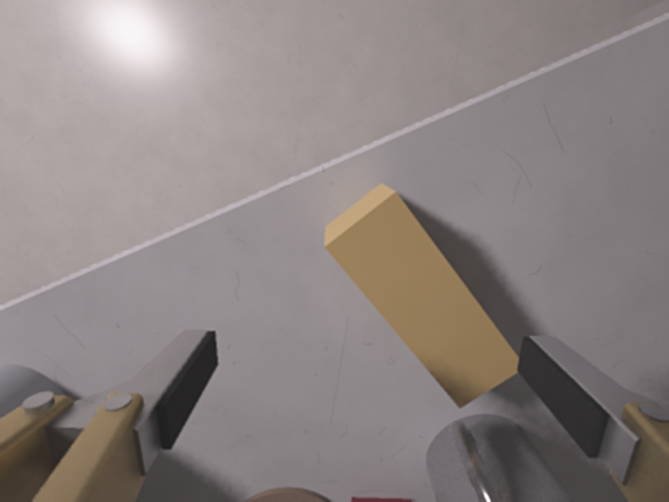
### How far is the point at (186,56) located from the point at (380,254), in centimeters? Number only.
75.2

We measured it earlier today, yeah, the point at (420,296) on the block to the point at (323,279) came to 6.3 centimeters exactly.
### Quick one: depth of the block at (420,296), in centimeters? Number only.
16.1

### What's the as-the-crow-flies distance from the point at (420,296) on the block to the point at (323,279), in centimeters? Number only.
6.3

